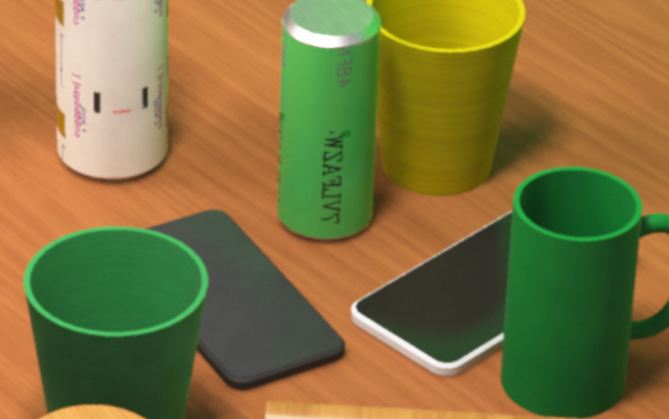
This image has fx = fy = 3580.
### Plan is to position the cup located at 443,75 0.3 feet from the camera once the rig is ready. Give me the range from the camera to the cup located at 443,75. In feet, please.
6.4 feet

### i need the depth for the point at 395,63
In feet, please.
6.4 feet

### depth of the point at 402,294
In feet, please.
6.3 feet

